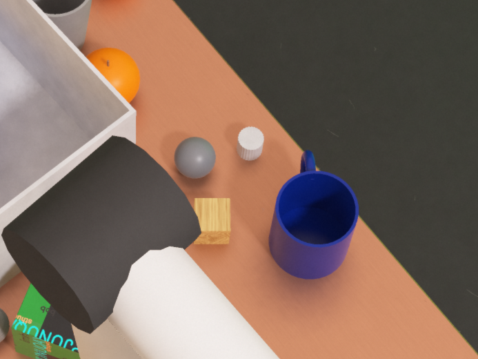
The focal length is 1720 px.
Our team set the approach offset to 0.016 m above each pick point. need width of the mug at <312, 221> 0.08 m
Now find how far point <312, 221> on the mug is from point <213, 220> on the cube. 0.11 m
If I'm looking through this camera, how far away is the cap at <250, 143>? 1.77 m
